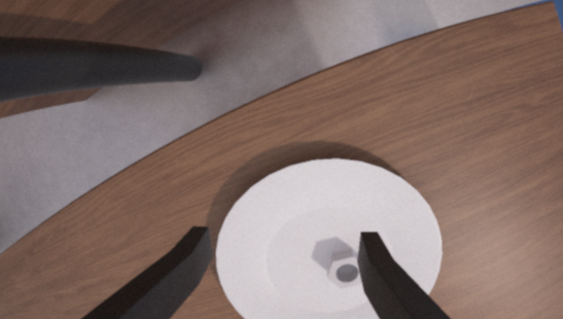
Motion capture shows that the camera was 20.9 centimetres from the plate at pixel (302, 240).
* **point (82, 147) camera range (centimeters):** 85.8
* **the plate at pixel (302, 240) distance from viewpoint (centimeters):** 20.9
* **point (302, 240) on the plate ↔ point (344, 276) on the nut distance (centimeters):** 4.2
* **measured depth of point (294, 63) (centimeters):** 74.3
